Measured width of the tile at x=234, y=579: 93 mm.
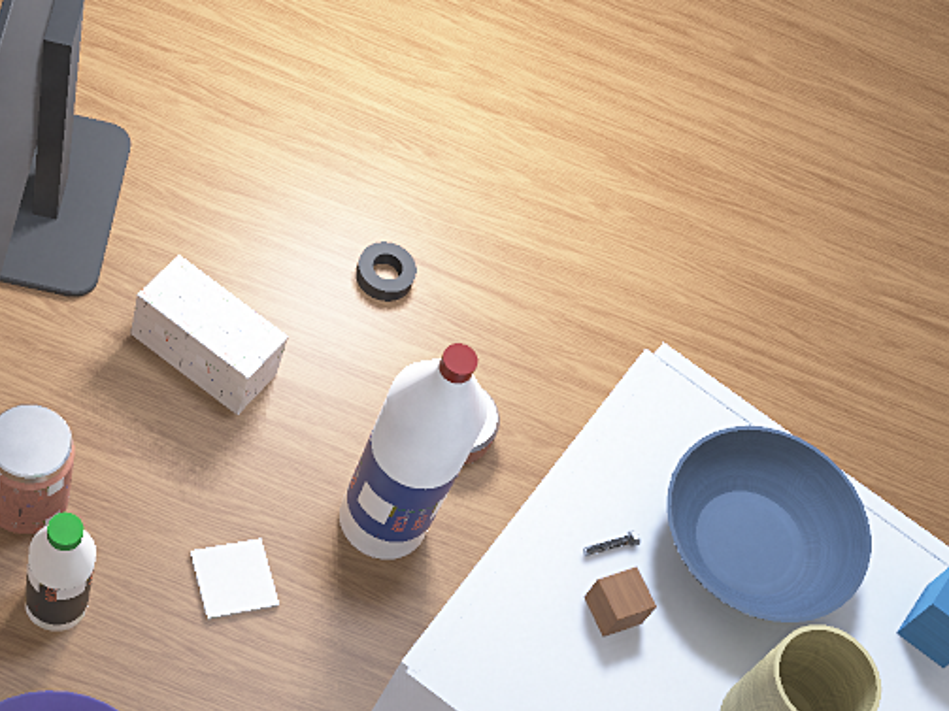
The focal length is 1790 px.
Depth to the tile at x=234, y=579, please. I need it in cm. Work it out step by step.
Physical span = 9.3 cm (given)
Edges: (198, 587), (268, 570)
Span in the image = √((268 - 198)² + (587 - 570)²) = 72 px
Distance = focal length · physical span / span in the image = 1790 · 9.3 / 72 = 231.2 cm
